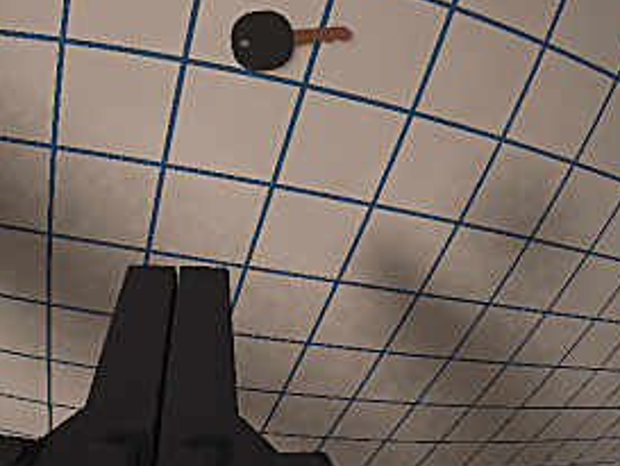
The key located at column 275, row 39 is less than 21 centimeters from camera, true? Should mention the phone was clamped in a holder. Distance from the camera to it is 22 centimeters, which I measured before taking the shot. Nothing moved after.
No.
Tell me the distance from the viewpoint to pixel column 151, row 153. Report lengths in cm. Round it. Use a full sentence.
The distance from the camera to pixel column 151, row 153 is 25 centimeters.
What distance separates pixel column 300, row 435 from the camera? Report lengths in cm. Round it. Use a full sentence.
The depth of pixel column 300, row 435 is 41 centimeters.
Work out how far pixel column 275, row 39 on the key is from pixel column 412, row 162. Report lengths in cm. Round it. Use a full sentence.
The segment joining pixel column 275, row 39 on the key and pixel column 412, row 162 has a length of 9 centimeters.
